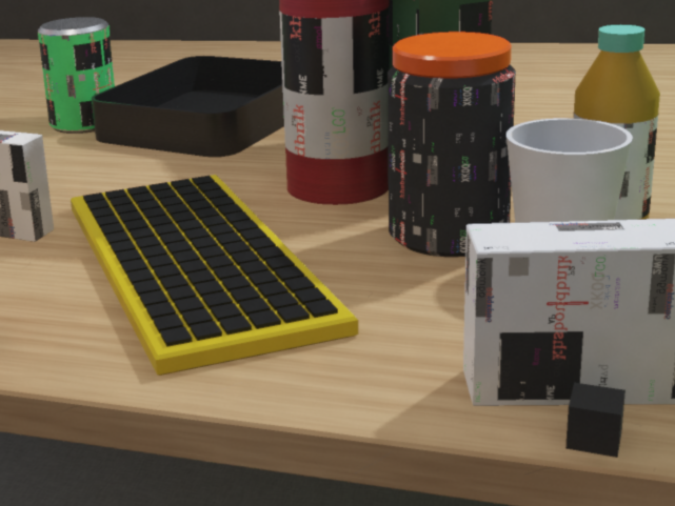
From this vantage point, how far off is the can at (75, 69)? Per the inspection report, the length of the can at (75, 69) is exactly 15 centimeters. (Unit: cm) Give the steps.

True size ≈ 15.0 cm (as stated)
Edges: (72, 17), (83, 133)
Size in pixels = sqrt((83 - 72)^2 + (133 - 17)^2) = 117 px
Focal length ≈ 1070 px
Depth = focal length * true size / size in pixels = 1070 * 15.0 / 117 = 137.2 cm
